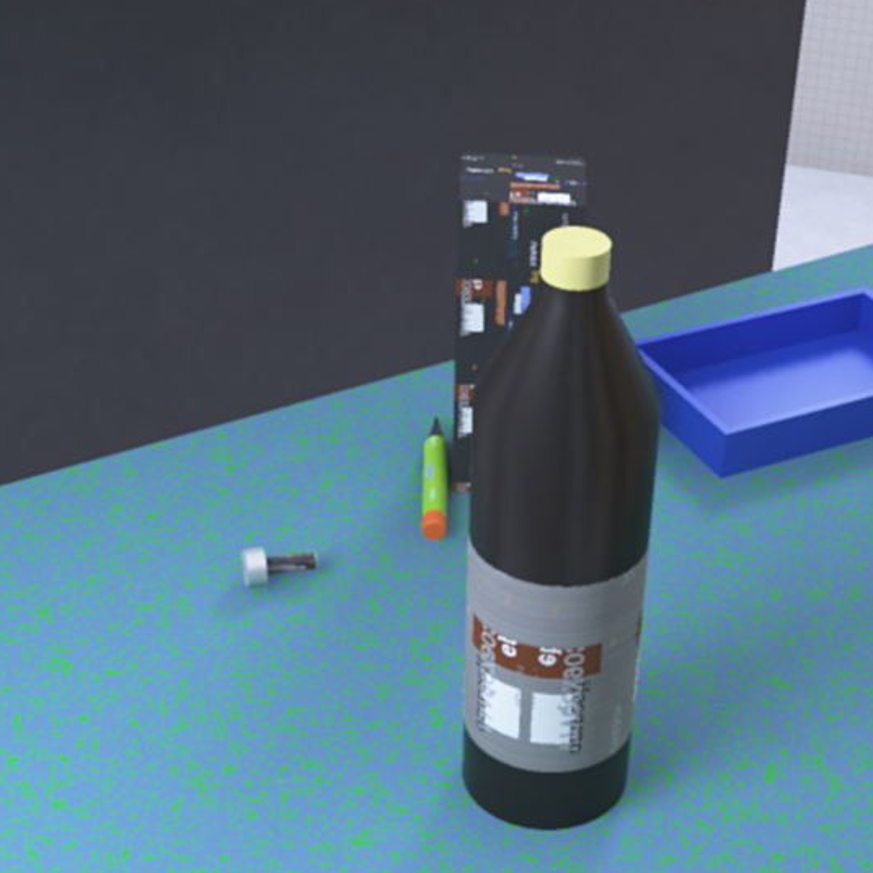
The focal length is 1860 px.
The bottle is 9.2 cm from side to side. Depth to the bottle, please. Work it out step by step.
True size = 9.2 cm (as stated)
Edges: (468, 526), (649, 531)
Size in pixels = √((649 − 468)² + (531 − 526)²) = 181 px
Depth = focal length × true size / size in pixels = 1860 × 9.2 / 181 = 94.5 cm
